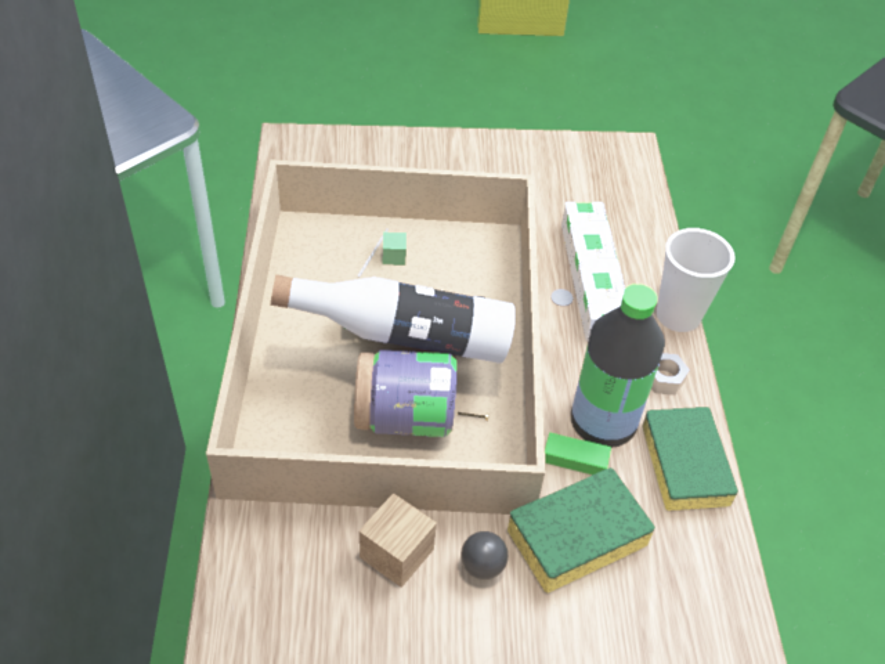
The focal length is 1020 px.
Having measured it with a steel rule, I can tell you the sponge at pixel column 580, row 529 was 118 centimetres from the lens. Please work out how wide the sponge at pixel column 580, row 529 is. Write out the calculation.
Distance ≈ 118.0 cm (as stated)
Endpoints: (562, 488), (600, 568)
Size in the image = sqrt((600 - 562)^2 + (568 - 488)^2) = 89 px
True size = distance * size in the image / focal length = 118.0 * 89 / 1020 = 10.3 cm
